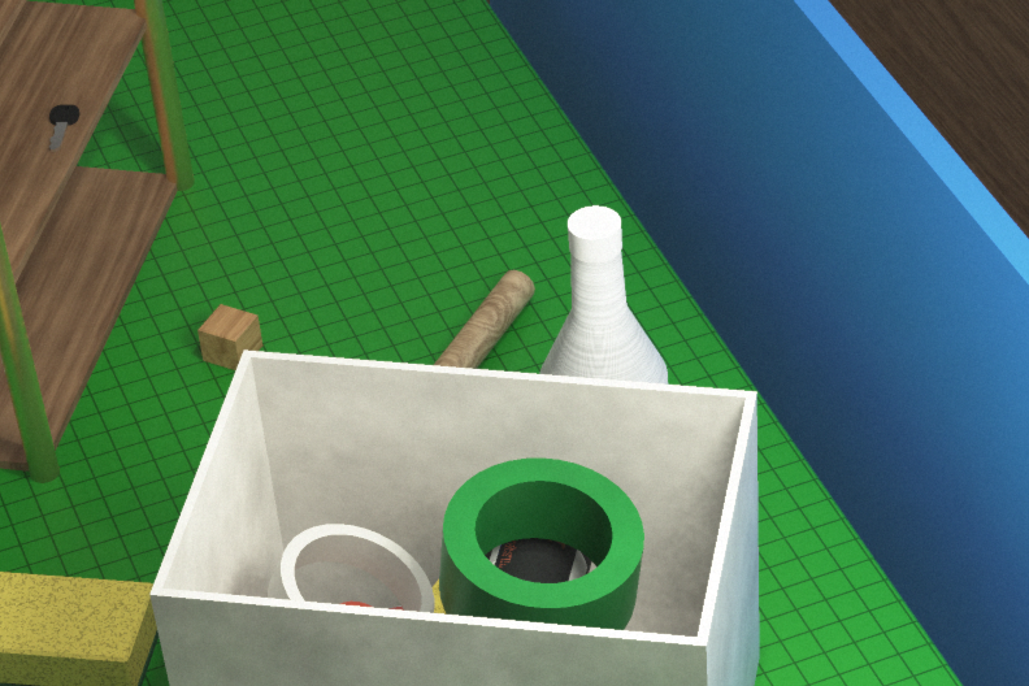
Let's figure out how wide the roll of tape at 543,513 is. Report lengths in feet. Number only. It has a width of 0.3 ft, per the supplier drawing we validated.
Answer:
0.3
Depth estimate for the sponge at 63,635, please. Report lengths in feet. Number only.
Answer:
5
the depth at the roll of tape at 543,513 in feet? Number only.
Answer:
4.6
